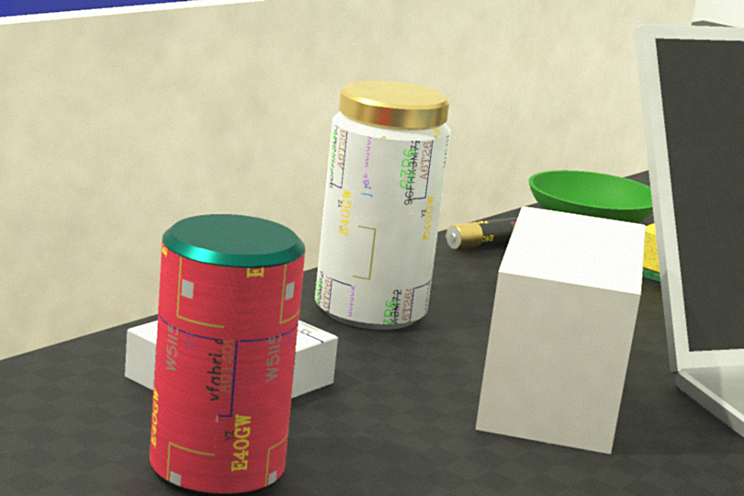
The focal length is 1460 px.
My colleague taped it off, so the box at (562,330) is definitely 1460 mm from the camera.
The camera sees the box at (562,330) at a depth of 1460 mm.
